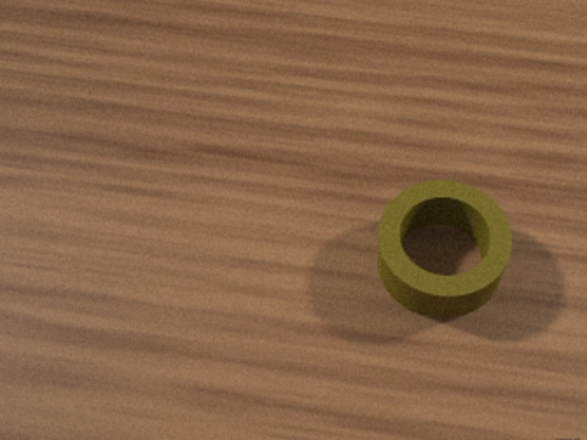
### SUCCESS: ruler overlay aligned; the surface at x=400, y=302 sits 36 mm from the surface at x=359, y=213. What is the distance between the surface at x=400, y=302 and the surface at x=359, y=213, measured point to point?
36 mm.

